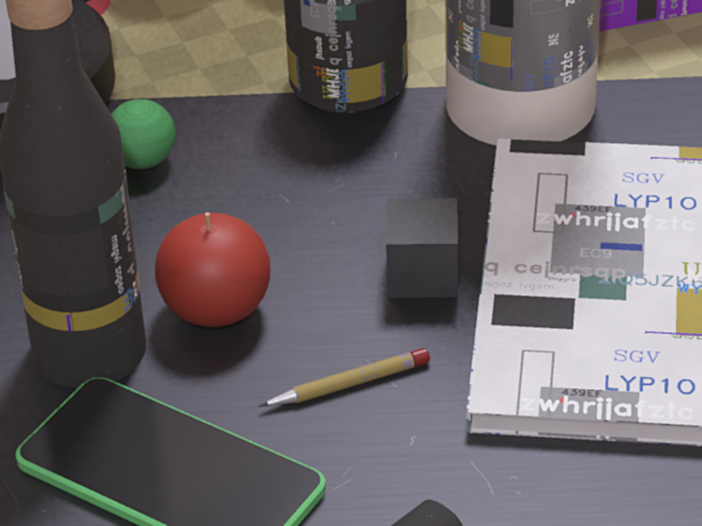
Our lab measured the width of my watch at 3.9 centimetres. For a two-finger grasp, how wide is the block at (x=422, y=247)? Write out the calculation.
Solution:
Distance from the camera ≈ 122.0 cm
Endpoints: (386, 247), (457, 247)
Span in the image = 457 - 386 = 71 px
Focal length ≈ 2330 px
Real span = distance from the camera · span in the image / focal length = 122.0 · 71 / 2330 = 3.7 cm
